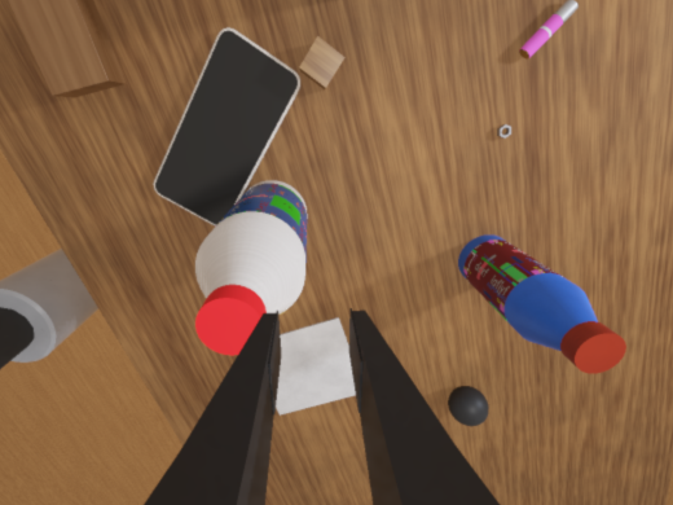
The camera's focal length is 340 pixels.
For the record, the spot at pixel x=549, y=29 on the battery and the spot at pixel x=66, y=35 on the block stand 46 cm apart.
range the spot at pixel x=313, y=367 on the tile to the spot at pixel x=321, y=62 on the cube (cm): 39
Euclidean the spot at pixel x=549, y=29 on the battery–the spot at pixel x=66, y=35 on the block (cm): 46
